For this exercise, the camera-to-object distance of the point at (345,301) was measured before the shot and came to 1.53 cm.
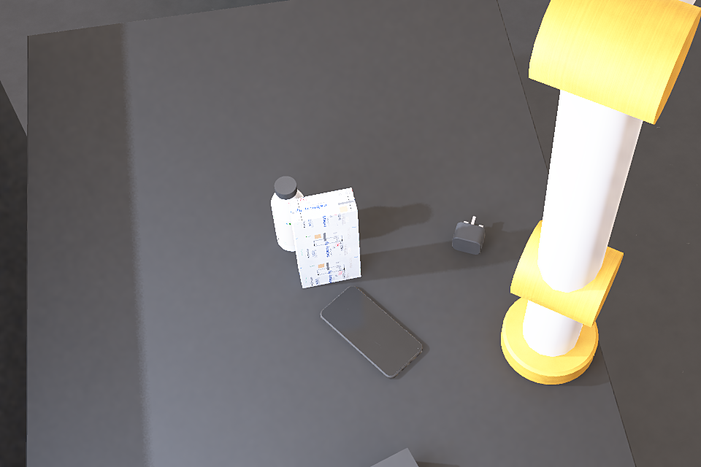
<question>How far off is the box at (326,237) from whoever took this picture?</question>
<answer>1.45 m</answer>
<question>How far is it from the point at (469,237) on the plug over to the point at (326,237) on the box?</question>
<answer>0.22 m</answer>
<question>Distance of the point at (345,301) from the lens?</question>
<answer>1.53 cm can't be right. It looks like about 1.53 m.</answer>
